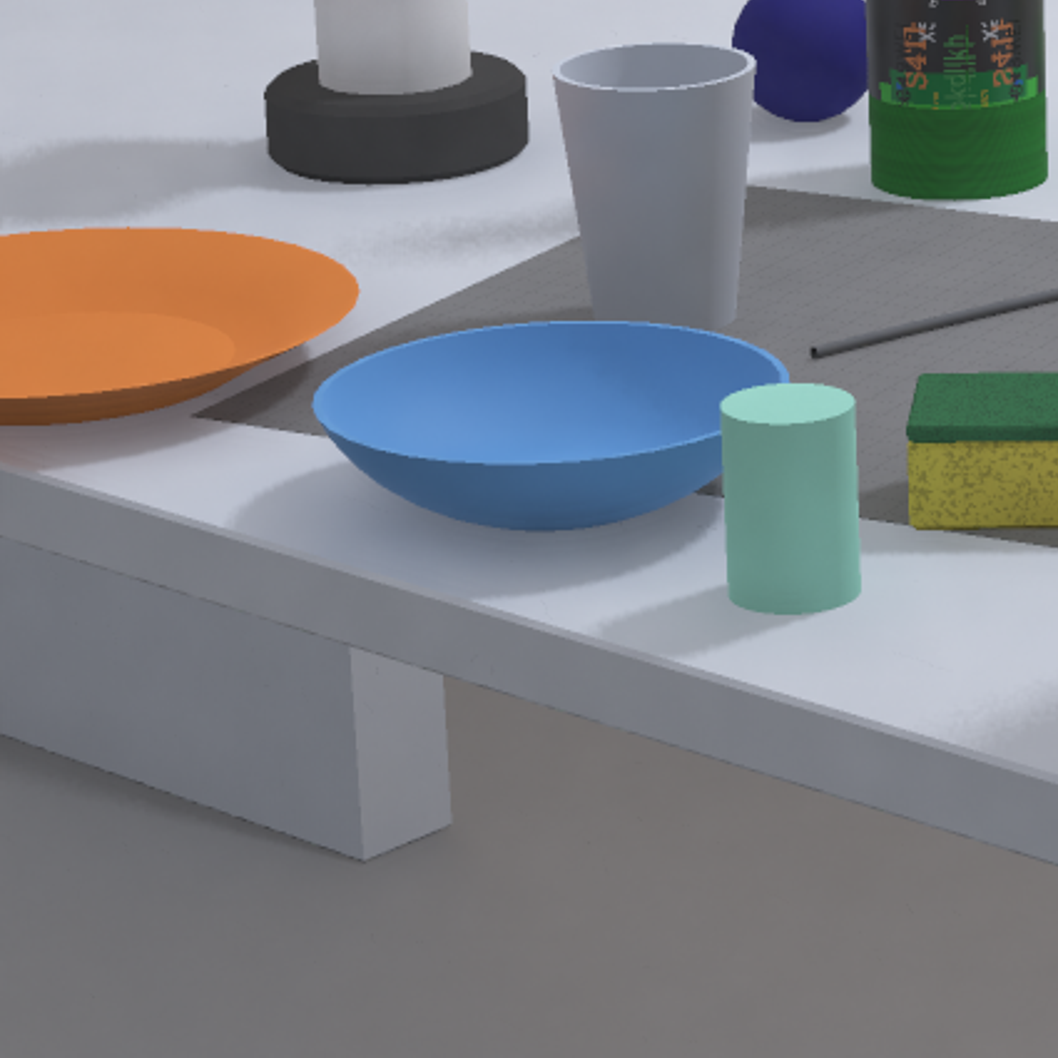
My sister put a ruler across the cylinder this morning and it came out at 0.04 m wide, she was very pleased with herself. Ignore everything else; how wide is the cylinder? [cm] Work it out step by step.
Physical size ≈ 4.0 cm (as stated)
No estimate is needed, so the answer is 4.0 cm.
